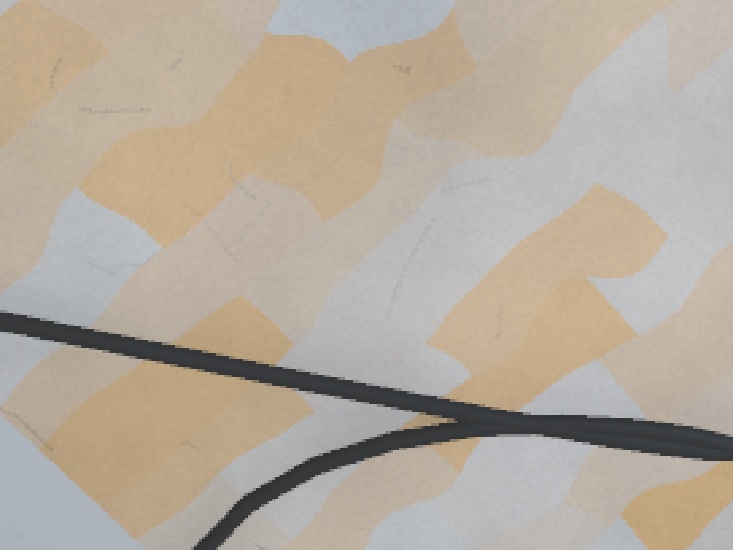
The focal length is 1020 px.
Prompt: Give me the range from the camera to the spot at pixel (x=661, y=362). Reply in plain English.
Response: It's roughly 0.174 m from the lens.

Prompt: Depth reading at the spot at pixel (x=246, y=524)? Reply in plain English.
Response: Its depth is about 0.19 m.

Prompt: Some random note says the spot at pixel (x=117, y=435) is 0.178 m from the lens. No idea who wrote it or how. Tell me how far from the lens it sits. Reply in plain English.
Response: Looks like 0.188 m.

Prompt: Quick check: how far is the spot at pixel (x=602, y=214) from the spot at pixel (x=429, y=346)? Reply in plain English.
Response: Around 0.037 m.

